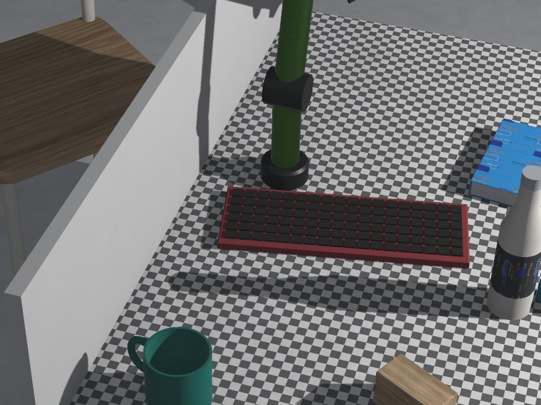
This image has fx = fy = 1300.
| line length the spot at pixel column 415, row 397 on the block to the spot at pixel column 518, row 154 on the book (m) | 0.6 |
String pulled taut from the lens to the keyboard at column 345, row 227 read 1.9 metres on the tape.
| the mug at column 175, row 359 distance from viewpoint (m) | 1.7 |
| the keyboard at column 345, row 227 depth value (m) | 1.9 |
